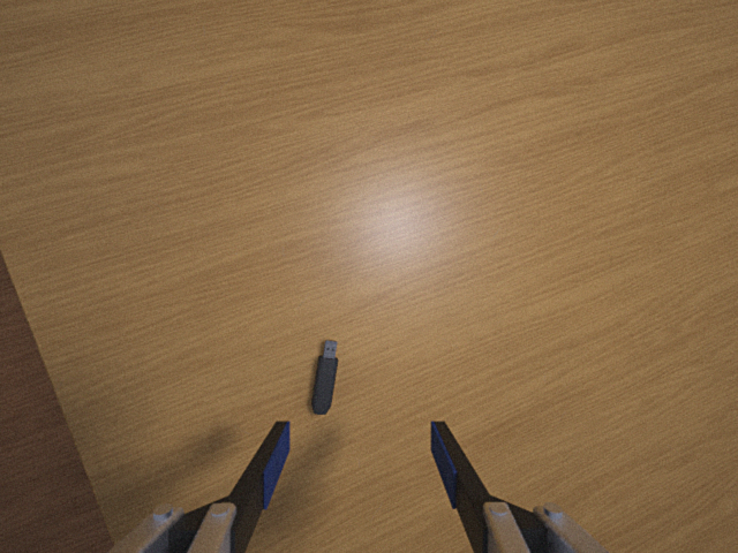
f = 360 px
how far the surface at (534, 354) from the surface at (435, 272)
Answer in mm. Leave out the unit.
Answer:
106
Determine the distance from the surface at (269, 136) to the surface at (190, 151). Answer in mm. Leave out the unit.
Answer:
53
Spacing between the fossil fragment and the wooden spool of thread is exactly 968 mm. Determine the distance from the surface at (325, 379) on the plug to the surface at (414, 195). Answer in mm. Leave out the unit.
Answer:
150
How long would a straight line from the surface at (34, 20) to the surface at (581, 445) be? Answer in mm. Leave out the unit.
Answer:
496
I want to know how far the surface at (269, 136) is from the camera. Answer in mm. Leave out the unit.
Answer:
252
